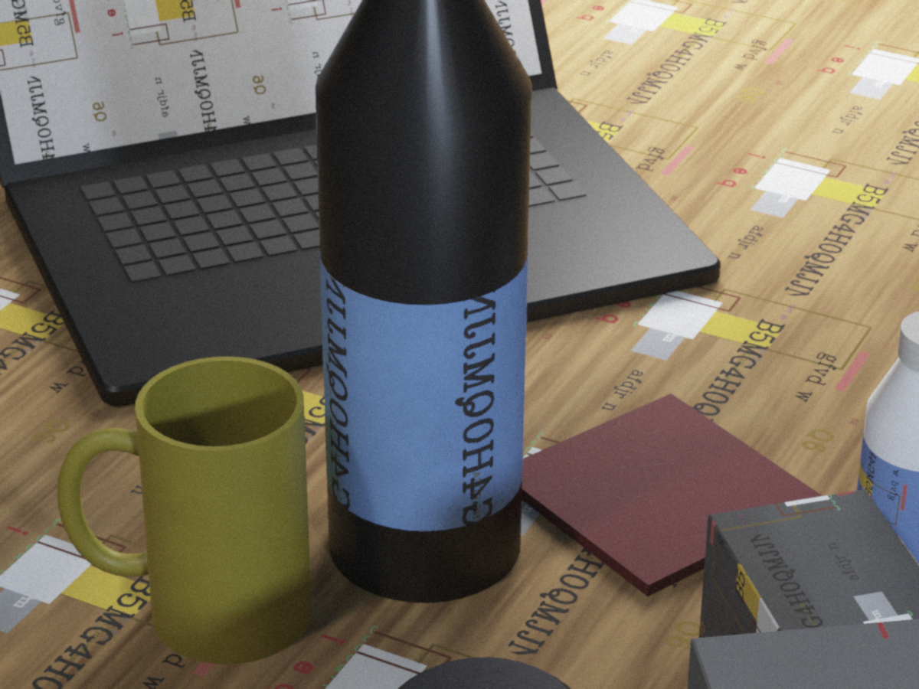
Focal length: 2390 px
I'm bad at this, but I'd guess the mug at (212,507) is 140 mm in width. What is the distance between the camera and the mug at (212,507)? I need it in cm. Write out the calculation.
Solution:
True span ≈ 10.6 cm
Opposite edges: (60, 516), (307, 507)
Apparent span = √((307 − 60)² + (516 − 507)²) = 247 px
Distance = focal length × true span ÷ apparent span = 2390 × 10.6 ÷ 247 = 102.6 cm
